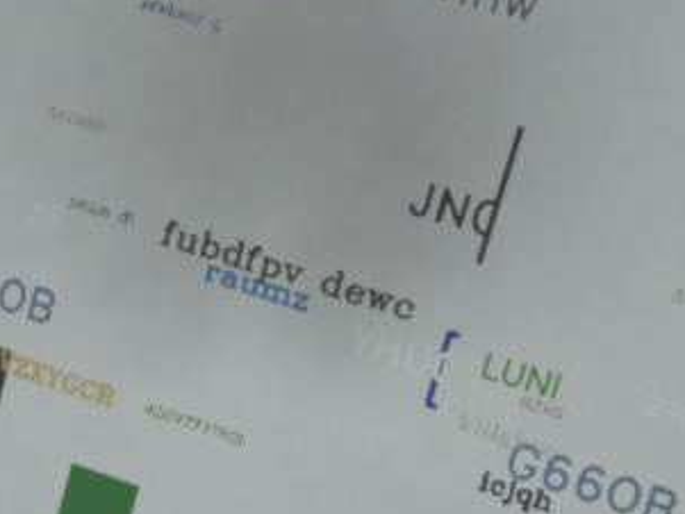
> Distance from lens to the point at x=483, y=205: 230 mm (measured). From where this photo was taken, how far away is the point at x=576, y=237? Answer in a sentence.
The depth is 231 mm.
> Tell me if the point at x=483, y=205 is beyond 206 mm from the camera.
yes
